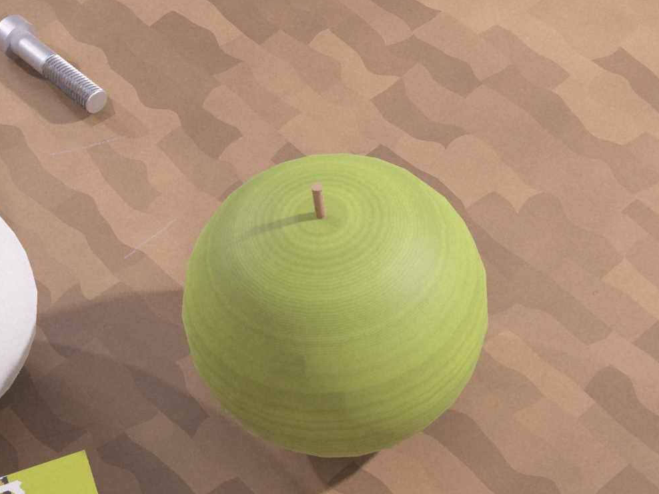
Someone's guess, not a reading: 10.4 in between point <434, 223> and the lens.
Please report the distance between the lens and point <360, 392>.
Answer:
About 17.7 in.
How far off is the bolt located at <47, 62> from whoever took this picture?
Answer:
About 22.9 in.
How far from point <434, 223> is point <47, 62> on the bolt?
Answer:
About 6.7 in.
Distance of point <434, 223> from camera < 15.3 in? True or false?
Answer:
False.
